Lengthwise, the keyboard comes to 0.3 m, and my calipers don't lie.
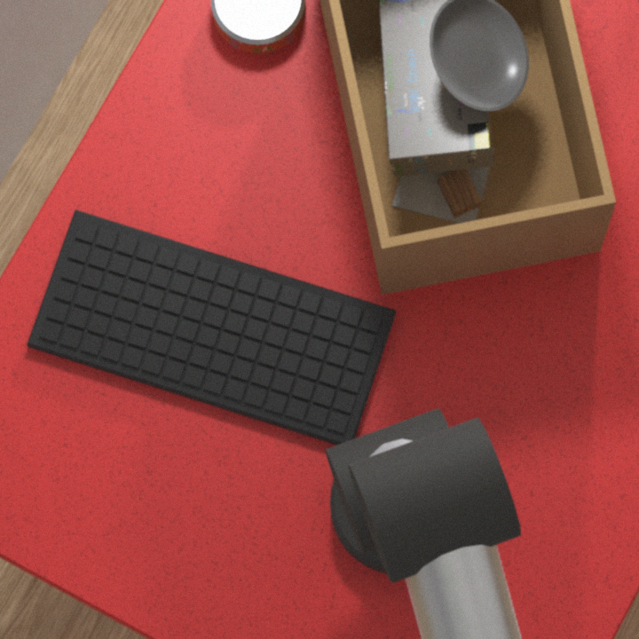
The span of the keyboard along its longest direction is 0.3 m.
